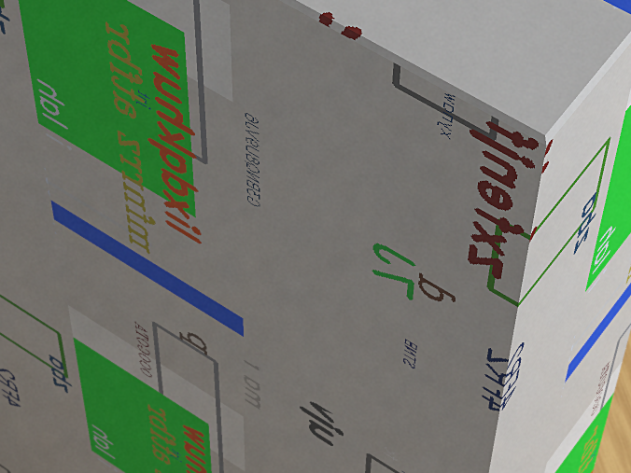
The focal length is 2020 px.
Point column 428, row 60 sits 0.276 meters from the camera.
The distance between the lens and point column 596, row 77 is 0.275 meters.
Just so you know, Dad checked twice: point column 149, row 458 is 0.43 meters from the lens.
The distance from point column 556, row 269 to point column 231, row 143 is 0.054 meters.
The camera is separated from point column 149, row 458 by 0.43 meters.
